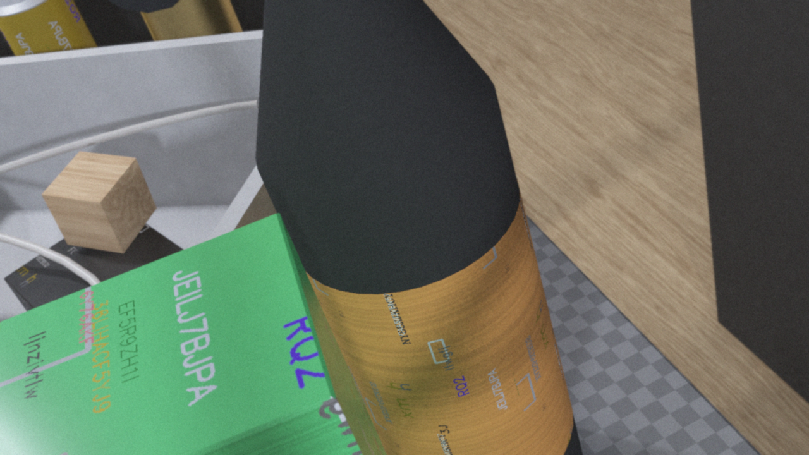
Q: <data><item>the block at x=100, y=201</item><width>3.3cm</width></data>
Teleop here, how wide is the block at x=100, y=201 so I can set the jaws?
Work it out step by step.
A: True size = 3.3 cm (given)
So the width is 3.3 cm.
